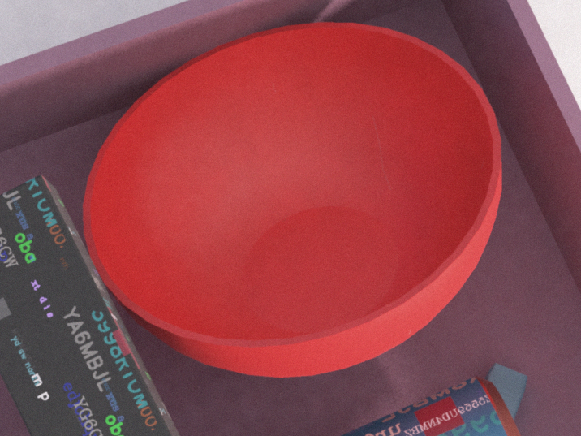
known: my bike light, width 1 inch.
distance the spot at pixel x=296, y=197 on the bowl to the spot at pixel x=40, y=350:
6 inches
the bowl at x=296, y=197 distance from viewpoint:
30 inches
